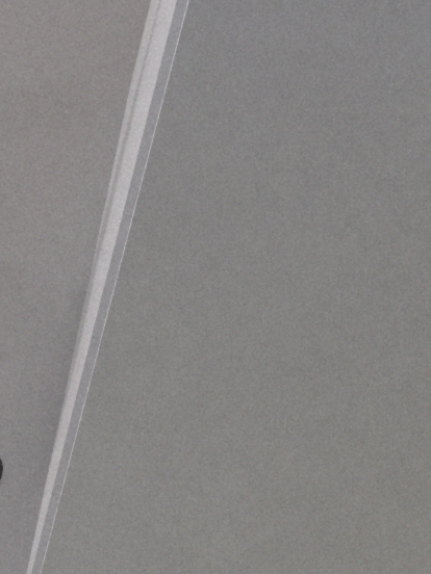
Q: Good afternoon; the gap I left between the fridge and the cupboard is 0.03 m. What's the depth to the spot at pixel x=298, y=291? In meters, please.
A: 0.777 metres.
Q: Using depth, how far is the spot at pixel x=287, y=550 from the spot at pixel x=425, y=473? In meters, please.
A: 0.072 metres.
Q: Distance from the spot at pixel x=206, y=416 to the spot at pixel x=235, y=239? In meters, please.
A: 0.09 metres.
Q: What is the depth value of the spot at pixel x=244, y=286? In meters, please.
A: 0.778 metres.
